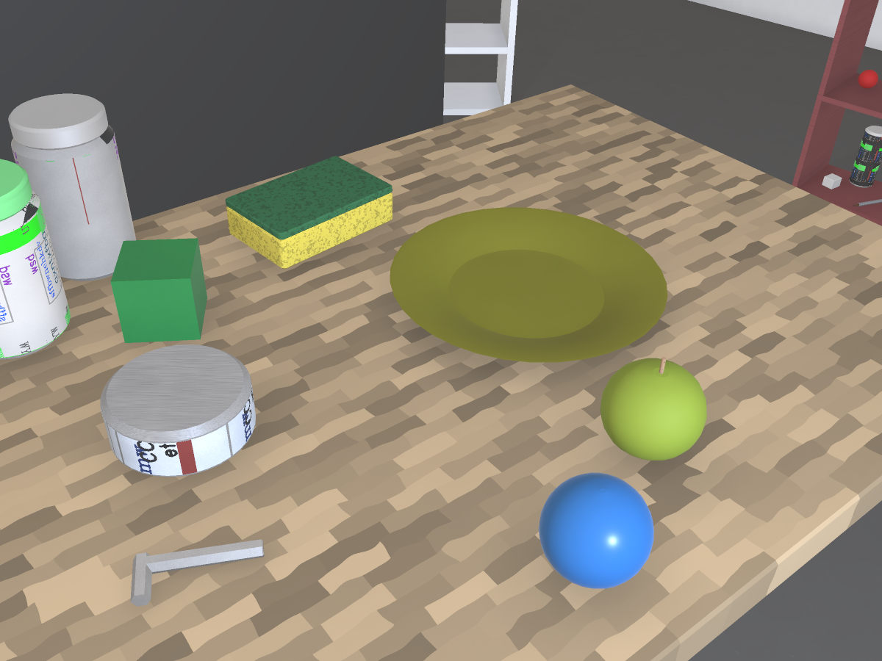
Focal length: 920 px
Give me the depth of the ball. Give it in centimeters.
43.3

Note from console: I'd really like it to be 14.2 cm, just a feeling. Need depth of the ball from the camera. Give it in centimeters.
43.3

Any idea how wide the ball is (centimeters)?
5.5

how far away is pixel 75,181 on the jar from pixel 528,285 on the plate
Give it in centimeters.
32.3

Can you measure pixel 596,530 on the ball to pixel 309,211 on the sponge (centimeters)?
36.7

